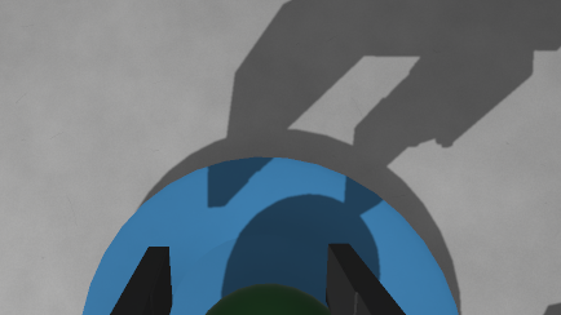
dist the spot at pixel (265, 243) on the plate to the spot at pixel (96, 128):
0.104 m.
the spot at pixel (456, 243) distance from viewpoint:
0.178 m.
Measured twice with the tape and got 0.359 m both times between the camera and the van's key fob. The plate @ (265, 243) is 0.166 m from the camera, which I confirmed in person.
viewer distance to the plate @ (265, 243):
0.166 m.
